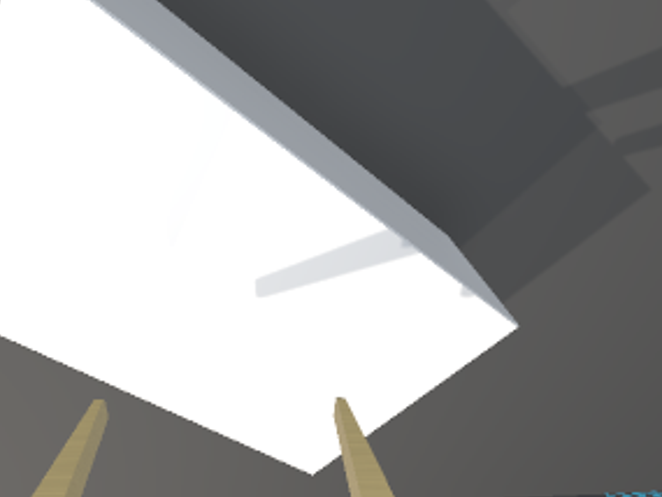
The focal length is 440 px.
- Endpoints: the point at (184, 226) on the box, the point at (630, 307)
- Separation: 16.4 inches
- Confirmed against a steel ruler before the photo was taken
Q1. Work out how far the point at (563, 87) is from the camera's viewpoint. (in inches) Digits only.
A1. 13.4

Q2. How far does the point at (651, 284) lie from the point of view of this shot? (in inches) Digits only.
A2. 17.4

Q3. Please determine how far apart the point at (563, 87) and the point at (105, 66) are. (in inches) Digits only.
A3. 11.4

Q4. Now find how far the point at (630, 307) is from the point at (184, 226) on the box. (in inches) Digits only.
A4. 16.4

